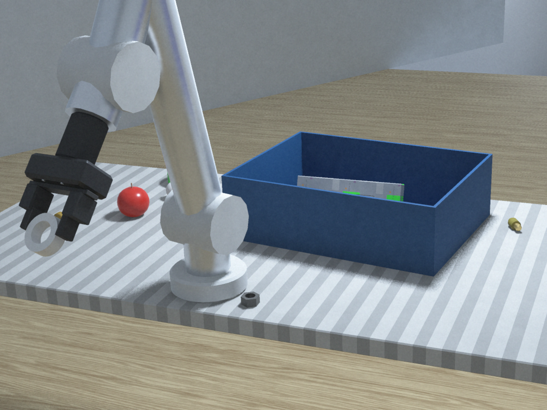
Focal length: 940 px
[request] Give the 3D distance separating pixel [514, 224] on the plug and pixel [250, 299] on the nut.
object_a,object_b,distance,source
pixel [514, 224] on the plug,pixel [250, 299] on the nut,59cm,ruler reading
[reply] 59cm.
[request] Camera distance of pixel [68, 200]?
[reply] Roughly 131.1cm.
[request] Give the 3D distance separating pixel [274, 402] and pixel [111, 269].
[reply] Roughly 117.1cm.
